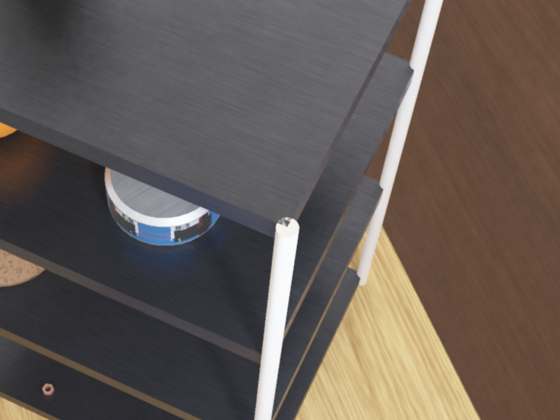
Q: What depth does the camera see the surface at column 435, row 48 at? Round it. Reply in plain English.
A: The camera is 141 centimetres from the surface at column 435, row 48.
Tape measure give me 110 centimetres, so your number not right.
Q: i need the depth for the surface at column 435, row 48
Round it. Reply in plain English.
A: 110 centimetres.
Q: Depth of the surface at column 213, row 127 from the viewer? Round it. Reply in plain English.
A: 51 centimetres from the camera.
